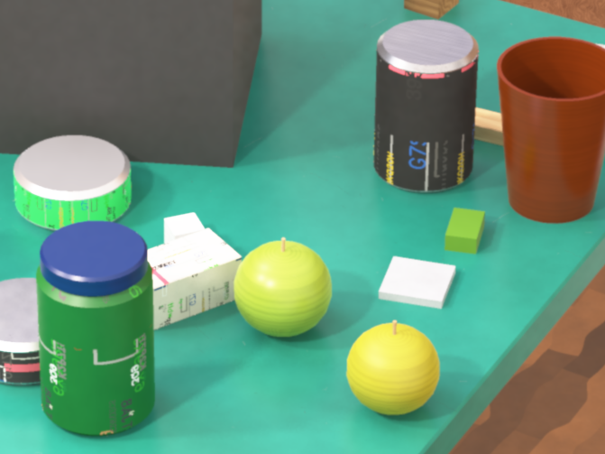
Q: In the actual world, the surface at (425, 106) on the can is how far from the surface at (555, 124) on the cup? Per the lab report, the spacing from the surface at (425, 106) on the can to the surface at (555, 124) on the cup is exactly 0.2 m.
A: 0.2 m
